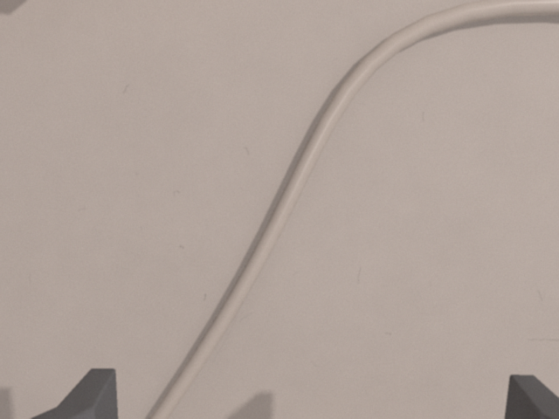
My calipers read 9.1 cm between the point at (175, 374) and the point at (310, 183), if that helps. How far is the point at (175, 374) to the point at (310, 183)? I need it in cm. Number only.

9.1

